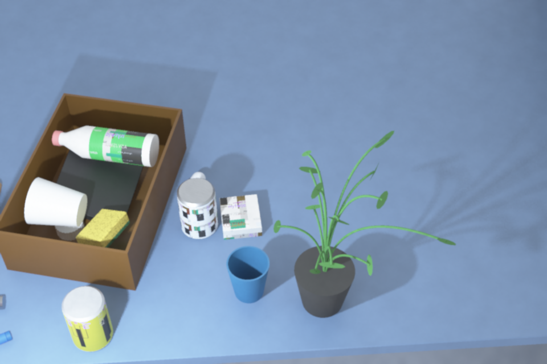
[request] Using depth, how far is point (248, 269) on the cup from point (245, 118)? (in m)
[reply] About 0.44 meters apart.
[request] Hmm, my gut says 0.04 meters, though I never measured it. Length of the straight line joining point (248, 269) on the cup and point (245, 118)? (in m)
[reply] I get 0.44 meters.
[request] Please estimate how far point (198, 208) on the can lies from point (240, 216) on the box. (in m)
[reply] Approximately 0.11 meters.
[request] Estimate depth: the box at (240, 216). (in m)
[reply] Depth: 1.69 meters.
